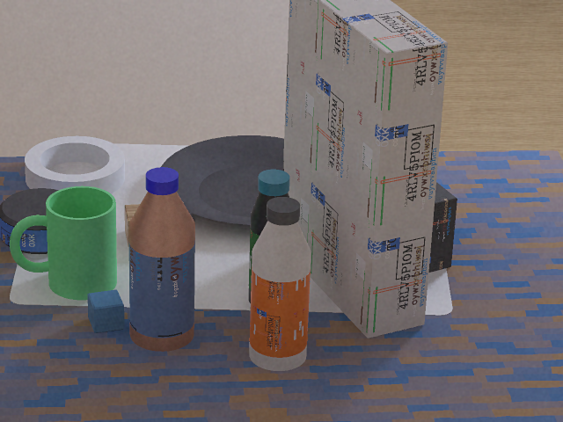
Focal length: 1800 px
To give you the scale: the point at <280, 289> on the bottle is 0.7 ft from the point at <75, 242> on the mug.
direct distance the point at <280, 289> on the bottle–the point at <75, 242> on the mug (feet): 0.7
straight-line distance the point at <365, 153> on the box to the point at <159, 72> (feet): 5.3
